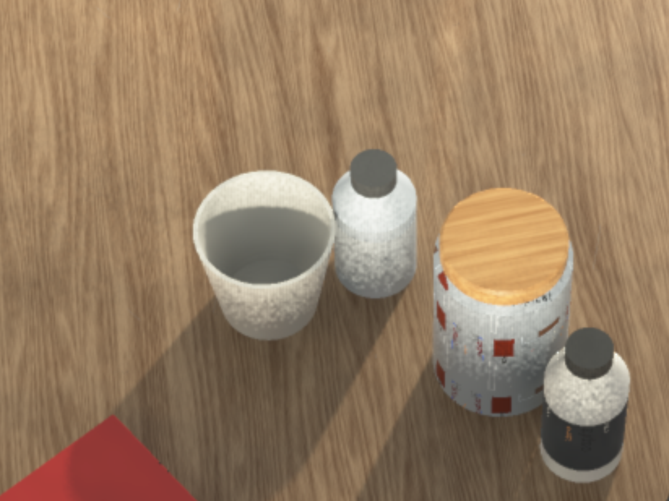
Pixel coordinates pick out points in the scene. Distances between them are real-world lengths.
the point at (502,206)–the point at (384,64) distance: 1 foot.
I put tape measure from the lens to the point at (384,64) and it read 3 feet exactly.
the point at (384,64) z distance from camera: 3 feet.
